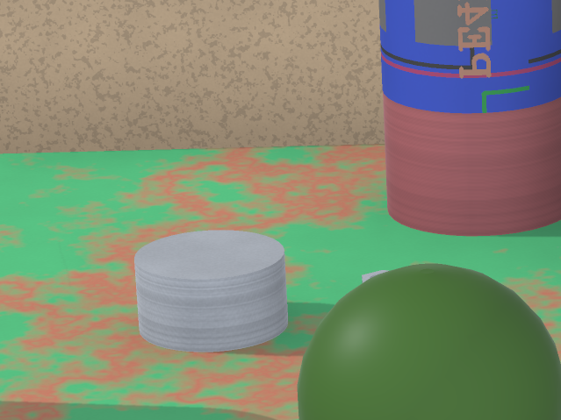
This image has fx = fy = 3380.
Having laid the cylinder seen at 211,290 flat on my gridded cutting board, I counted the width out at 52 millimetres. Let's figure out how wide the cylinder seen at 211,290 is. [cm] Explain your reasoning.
Physical size: about 5.2 cm, as given
Answer: 5.2 cm
